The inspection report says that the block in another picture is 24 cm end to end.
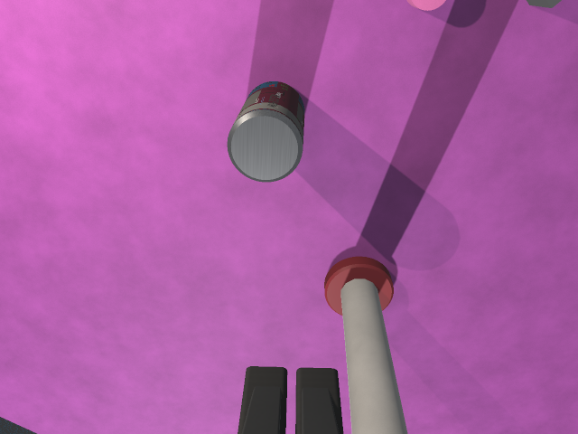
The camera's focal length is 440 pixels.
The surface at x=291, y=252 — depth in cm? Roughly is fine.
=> approximately 58 cm
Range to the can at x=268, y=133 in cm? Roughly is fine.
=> approximately 38 cm
